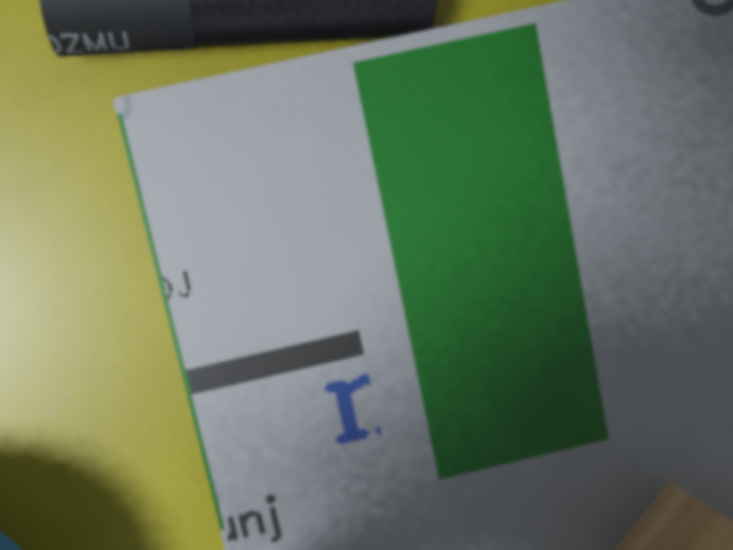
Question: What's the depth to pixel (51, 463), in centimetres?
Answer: 15.3 cm

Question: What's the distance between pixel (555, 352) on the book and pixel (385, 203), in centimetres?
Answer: 4.1 cm

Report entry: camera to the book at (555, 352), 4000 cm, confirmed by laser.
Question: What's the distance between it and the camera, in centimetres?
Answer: 4000 cm can't be right. It looks like about 15 cm.

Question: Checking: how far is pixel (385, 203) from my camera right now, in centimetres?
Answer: 14.4 cm

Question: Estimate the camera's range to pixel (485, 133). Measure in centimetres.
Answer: 14.5 cm

